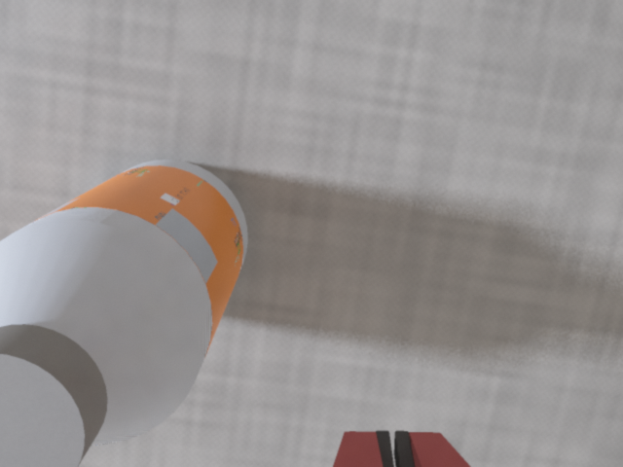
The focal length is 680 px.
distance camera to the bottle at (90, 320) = 138 mm.
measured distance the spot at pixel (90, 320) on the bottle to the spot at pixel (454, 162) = 150 mm.
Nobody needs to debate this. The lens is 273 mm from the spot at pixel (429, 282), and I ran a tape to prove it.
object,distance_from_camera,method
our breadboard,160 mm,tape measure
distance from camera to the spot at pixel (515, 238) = 268 mm.
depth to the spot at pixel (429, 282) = 273 mm.
